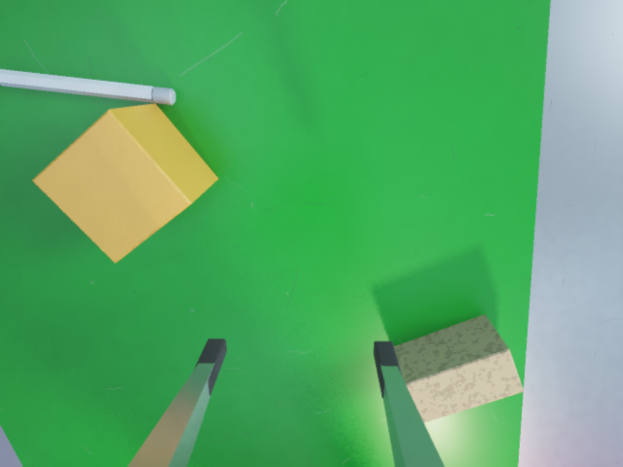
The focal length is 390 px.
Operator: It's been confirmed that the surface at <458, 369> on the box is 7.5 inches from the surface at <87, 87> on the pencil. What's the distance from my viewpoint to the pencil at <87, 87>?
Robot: The depth is 6 inches.
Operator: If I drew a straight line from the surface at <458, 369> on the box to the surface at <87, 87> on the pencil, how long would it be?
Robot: 7.5 inches
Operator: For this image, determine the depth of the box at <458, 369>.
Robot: It's 6.7 inches away.
